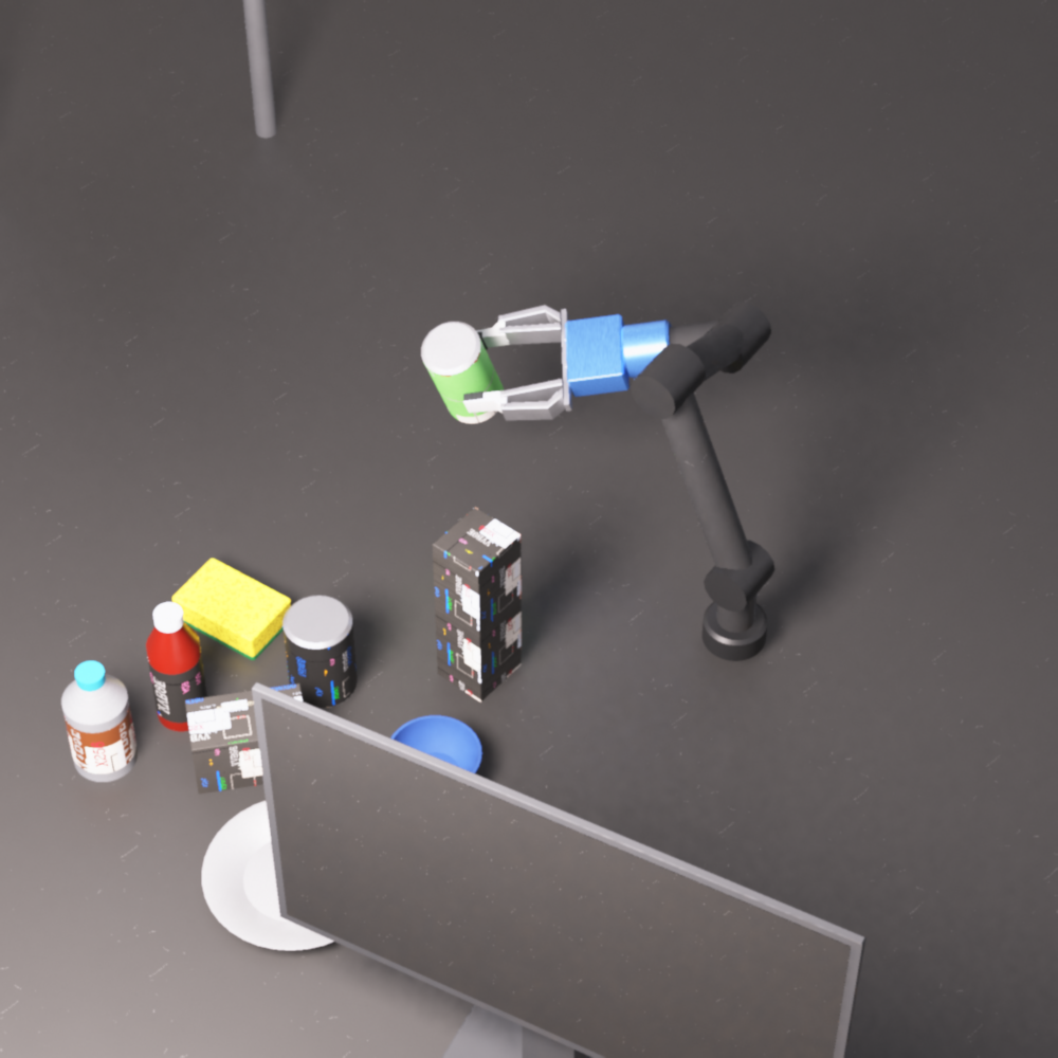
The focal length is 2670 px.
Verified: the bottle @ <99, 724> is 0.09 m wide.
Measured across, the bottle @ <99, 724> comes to 0.09 m.
